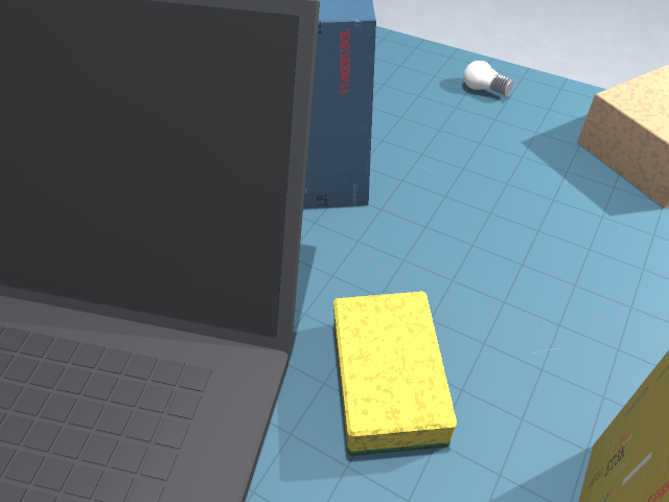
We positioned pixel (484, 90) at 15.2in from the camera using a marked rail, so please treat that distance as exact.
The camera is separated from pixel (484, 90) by 15.2in.
